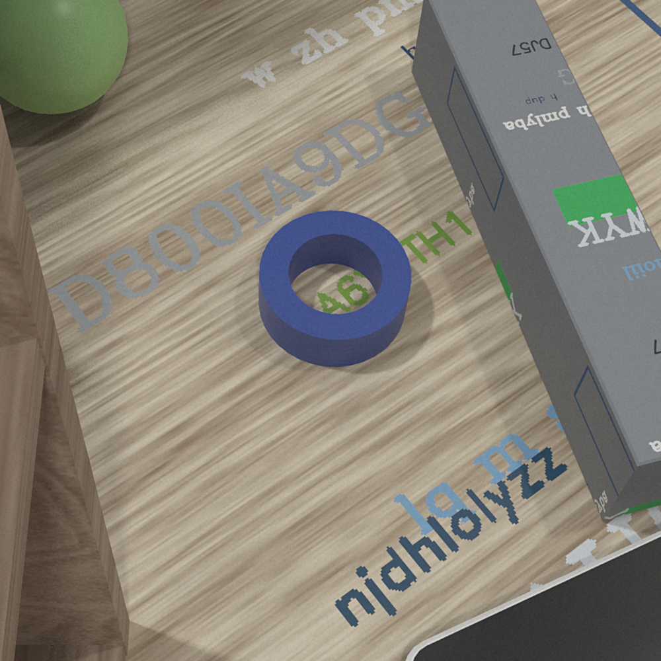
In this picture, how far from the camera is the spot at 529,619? Around 39.9 cm
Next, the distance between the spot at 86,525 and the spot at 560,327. Around 18.2 cm
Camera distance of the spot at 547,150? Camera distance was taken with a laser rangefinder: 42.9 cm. 42.9 cm
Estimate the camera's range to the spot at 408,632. Around 39.1 cm
